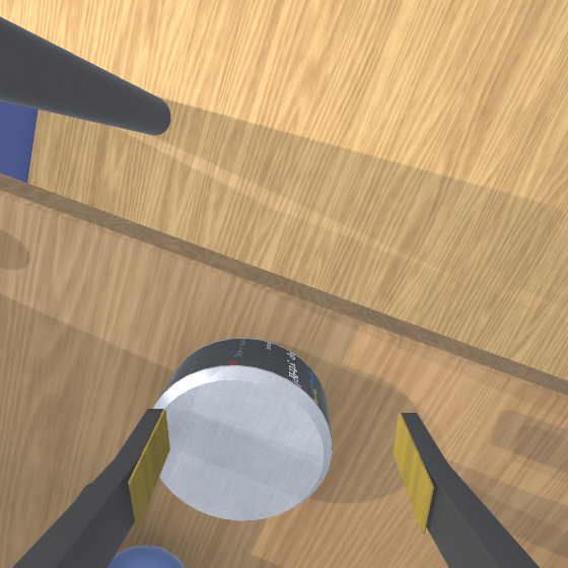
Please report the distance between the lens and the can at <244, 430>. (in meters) 0.158 m
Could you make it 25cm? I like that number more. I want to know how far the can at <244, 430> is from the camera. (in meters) 0.158 m
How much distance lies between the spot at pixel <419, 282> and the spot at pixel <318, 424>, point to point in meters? 0.918 m
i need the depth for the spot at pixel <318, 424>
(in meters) 0.157 m
